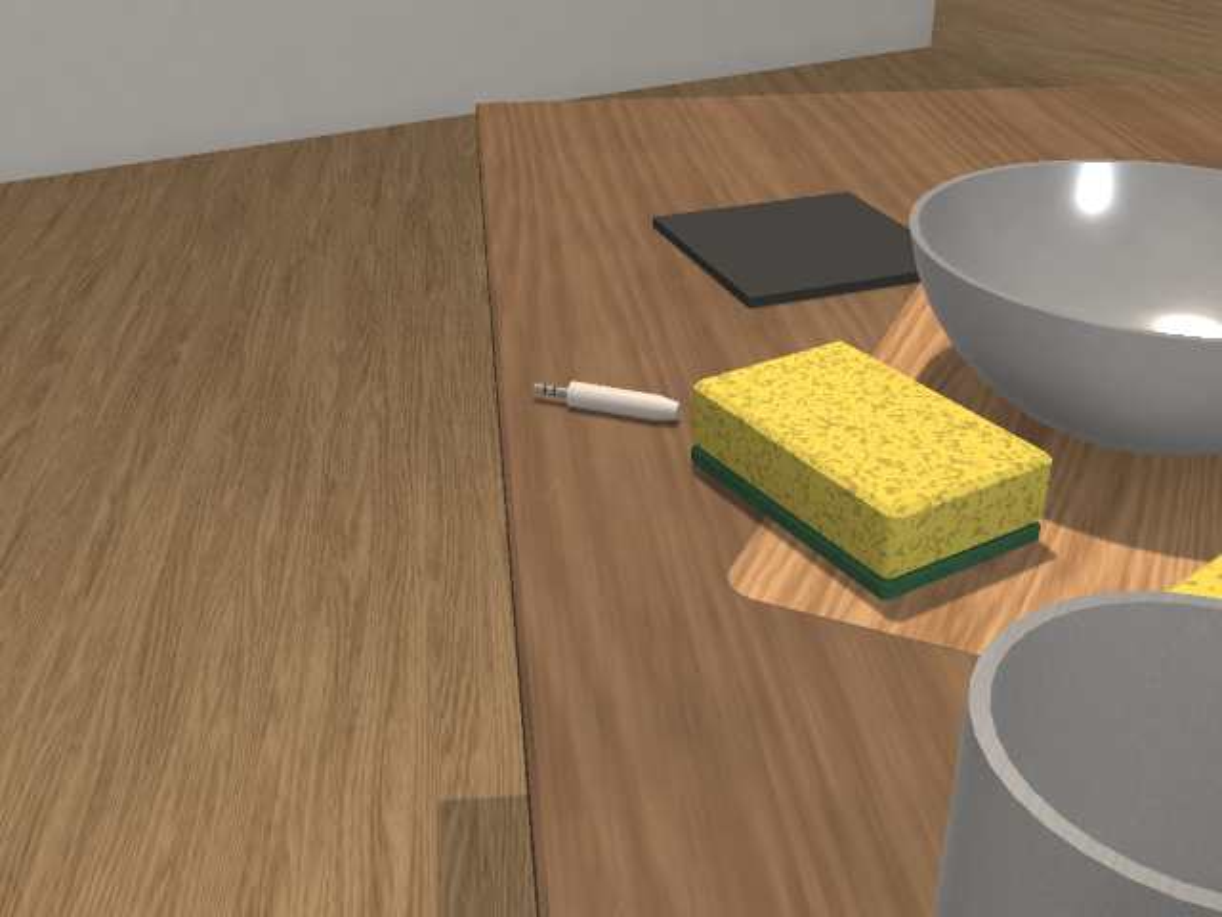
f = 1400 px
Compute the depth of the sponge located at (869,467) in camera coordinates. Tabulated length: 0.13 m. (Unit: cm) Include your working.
True span = 13.0 cm, as given
Edges: (700, 382), (1009, 550)
Apparent span = √((1009 - 700)² + (550 - 382)²) = 352 px
Depth = focal length × true span / apparent span = 1400 × 13.0 / 352 = 51.7 cm
